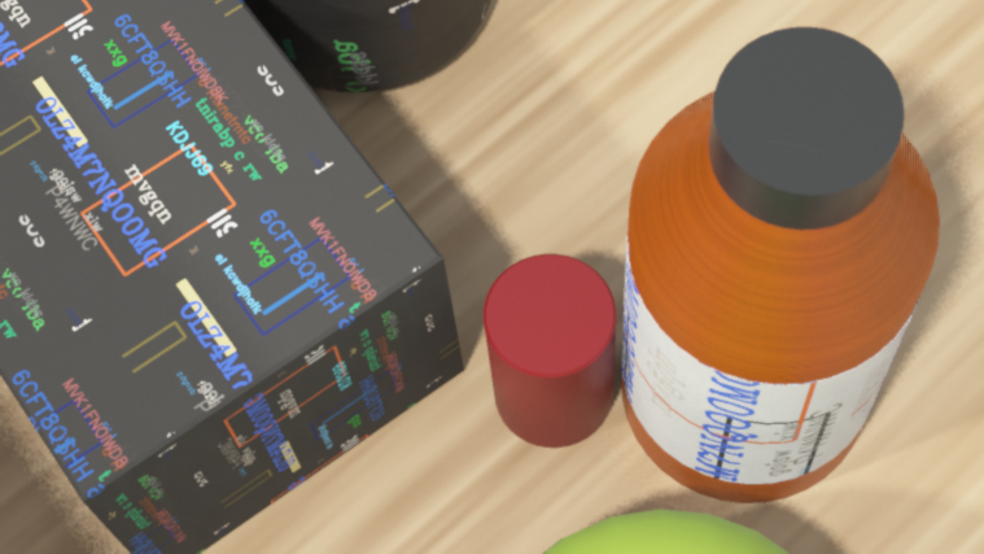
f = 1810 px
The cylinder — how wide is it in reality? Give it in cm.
around 2.5 cm

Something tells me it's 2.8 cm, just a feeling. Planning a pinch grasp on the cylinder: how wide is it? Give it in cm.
around 2.5 cm

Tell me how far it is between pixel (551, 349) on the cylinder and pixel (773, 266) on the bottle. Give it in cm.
around 7.1 cm

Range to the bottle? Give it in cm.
around 29.9 cm

